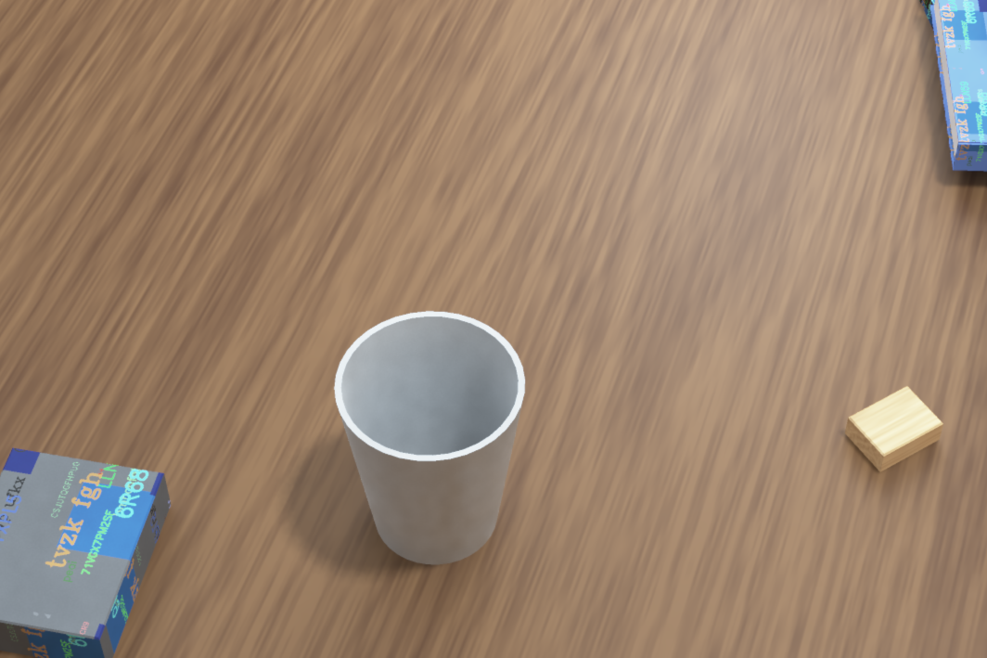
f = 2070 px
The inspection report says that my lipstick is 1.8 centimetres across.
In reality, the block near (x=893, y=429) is 4.1 centimetres wide.
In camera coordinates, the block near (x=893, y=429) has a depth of 103.8 centimetres.
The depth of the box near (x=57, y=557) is 96.8 centimetres.
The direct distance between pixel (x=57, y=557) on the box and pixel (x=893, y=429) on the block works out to 41.3 centimetres.
